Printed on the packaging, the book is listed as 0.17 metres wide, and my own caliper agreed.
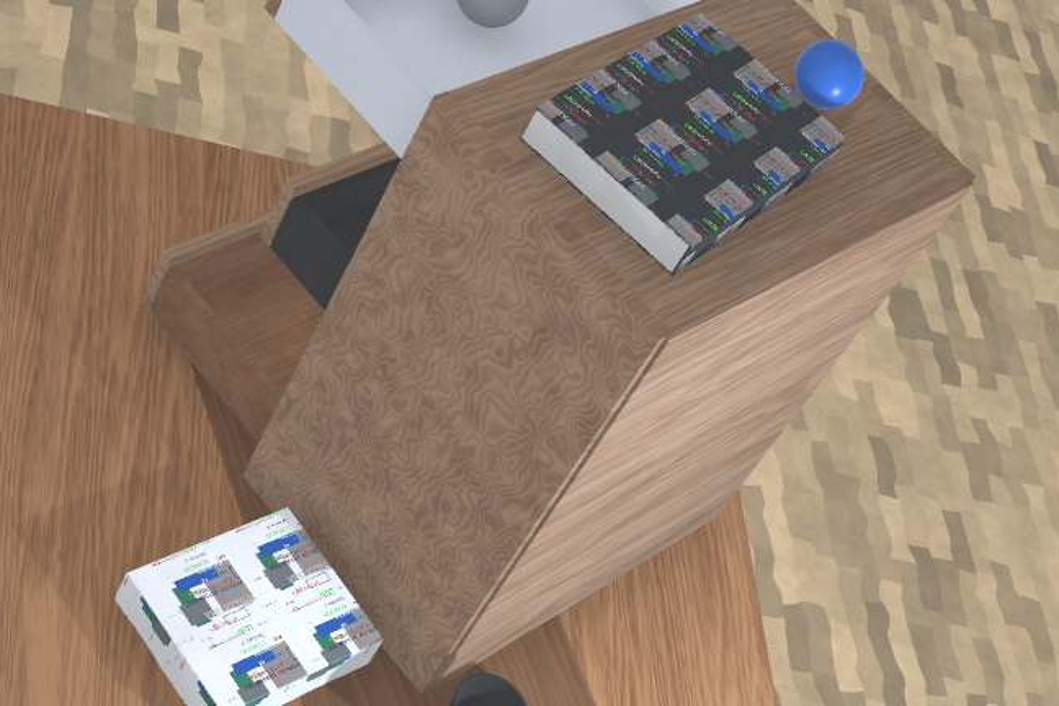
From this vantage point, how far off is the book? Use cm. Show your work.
True size ≈ 17.0 cm (as stated)
Opposite edges: (604, 68), (762, 210)
Size in pixels = √((762 - 604)² + (210 - 68)²) = 212 px
Focal length ≈ 2210 px
Depth = focal length × true size / size in pixels = 2210 × 17.0 / 212 = 177.2 cm
